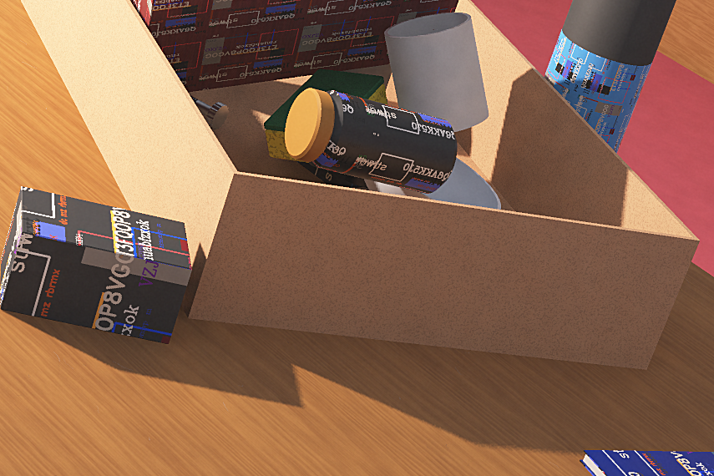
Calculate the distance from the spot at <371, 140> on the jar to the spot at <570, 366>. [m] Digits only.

0.24

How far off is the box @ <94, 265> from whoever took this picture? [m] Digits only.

1.54

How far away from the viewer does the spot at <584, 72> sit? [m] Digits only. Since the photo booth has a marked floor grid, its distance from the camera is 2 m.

2

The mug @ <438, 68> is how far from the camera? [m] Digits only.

1.84

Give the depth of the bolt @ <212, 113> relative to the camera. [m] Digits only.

1.95

